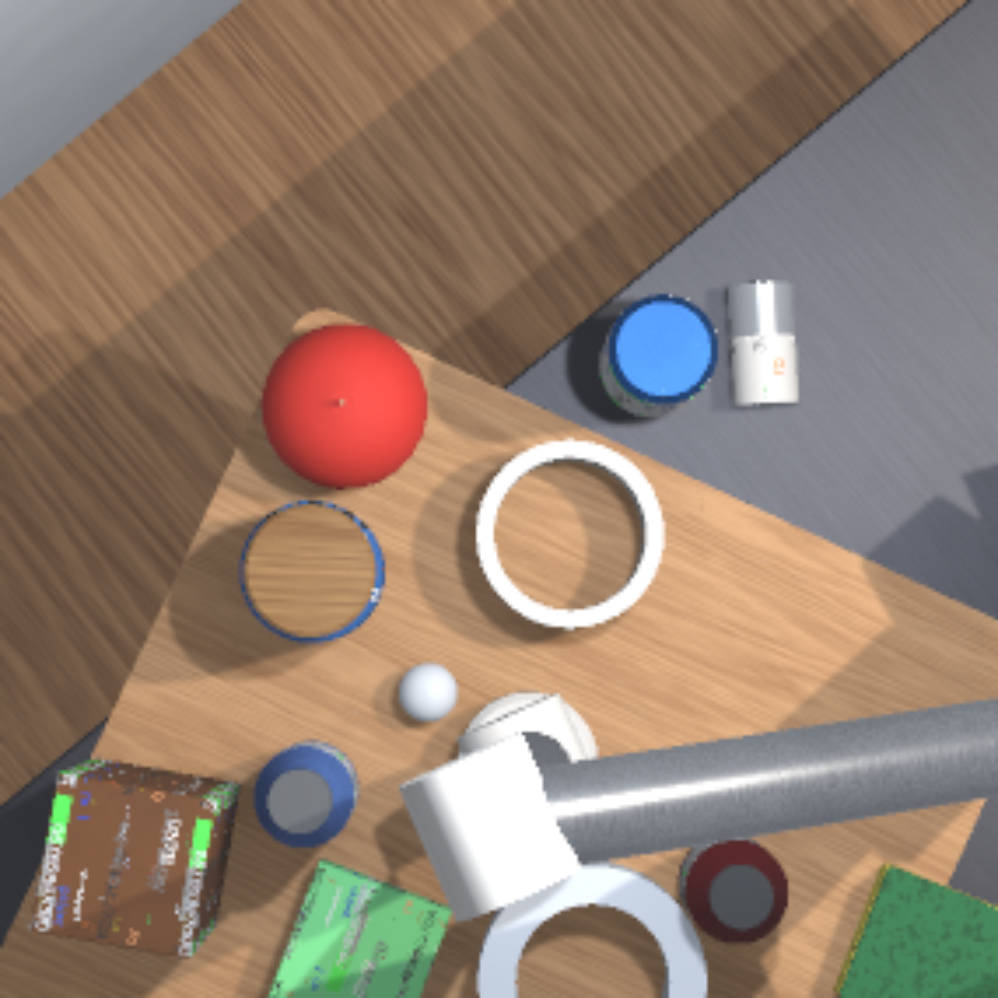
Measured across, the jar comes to 0.2 ft.
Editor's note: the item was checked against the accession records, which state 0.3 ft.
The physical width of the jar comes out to 0.3 ft.
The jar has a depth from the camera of 8.8 ft.
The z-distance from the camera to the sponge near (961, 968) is 9 ft.
